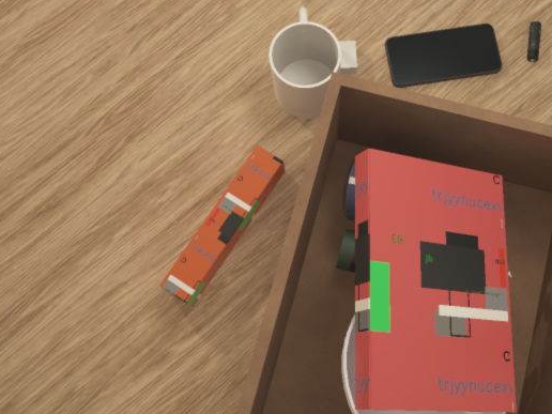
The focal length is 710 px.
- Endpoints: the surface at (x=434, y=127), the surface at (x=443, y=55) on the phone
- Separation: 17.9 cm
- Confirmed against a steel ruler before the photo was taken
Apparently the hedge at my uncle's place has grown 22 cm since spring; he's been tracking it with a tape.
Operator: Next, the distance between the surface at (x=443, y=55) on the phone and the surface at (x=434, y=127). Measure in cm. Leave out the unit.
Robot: 17.9
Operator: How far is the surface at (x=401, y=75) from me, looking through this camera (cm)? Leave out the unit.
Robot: 87.4
